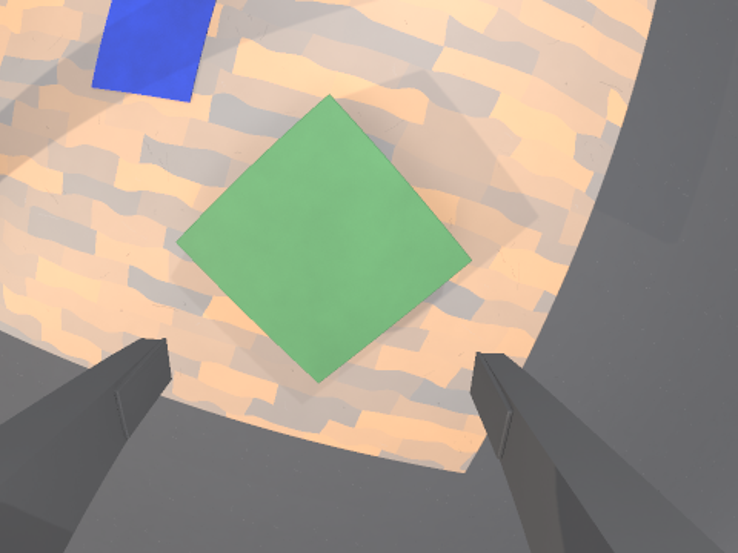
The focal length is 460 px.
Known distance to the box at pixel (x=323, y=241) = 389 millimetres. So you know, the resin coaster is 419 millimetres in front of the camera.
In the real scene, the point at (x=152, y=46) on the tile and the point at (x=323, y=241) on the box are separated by 278 millimetres, point to point.
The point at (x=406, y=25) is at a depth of 407 millimetres.
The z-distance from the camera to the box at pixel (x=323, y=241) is 389 millimetres.
